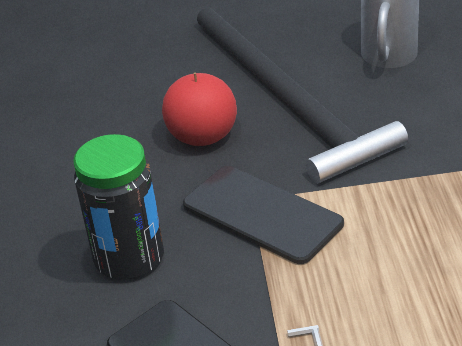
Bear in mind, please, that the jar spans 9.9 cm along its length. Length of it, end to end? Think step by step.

Physical size ≈ 9.9 cm (your figure)
Answer: 9.9 cm
